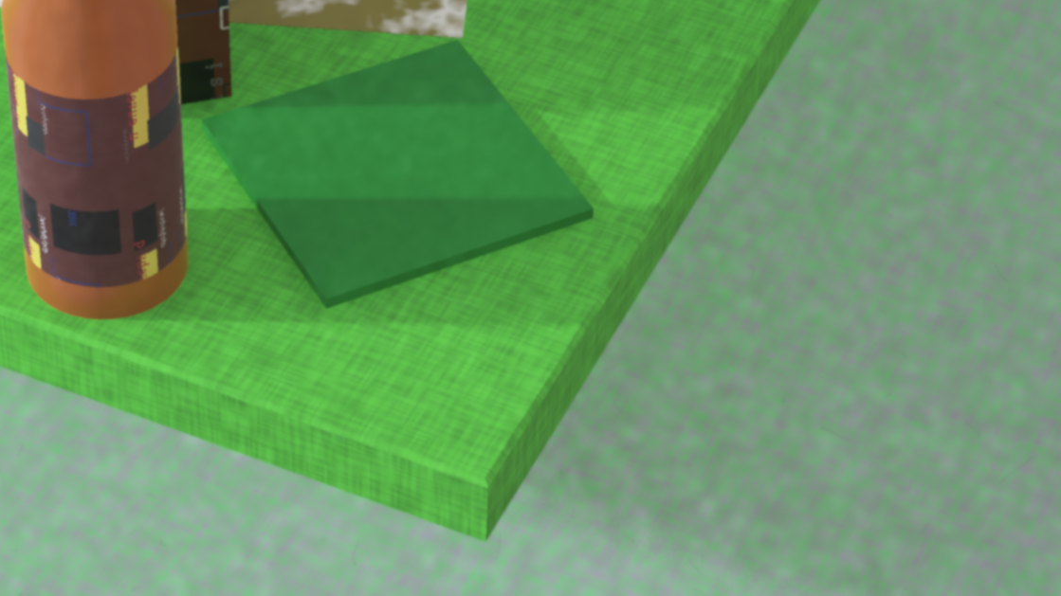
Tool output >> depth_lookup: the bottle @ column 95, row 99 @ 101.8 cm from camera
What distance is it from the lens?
That's 101.8 cm.

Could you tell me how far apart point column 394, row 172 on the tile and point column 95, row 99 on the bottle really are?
It comes to 15 cm.

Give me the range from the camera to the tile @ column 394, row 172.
It's 113.4 cm away.

